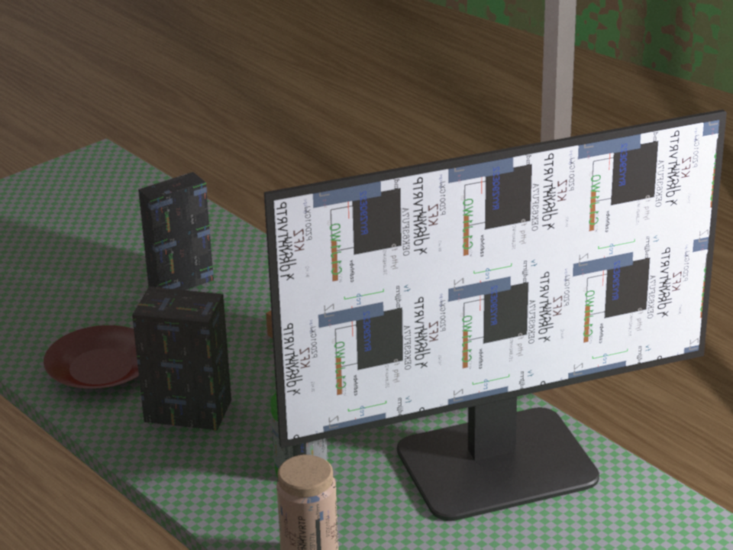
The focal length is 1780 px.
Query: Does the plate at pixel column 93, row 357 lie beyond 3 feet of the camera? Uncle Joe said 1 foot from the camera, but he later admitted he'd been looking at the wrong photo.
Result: Yep
